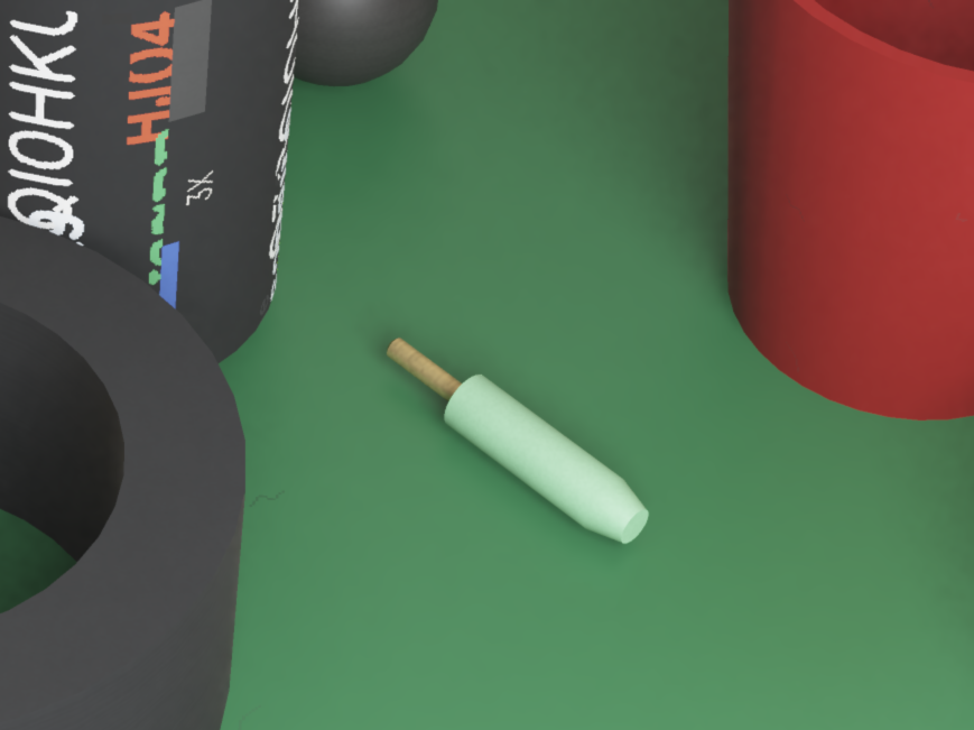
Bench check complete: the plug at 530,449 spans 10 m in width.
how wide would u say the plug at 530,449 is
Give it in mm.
That 10 m doesn't fit this picture. I'd estimate 10 millimetres.
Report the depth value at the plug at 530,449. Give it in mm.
589 millimetres
